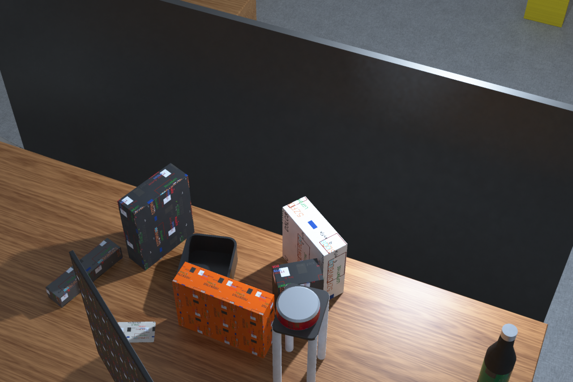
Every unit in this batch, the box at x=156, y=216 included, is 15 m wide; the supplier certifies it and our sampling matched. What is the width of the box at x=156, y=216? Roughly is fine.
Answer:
15 m can't be right. It looks like about 0.2 m.
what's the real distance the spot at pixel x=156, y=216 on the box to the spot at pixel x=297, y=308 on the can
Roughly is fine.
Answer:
0.5 m
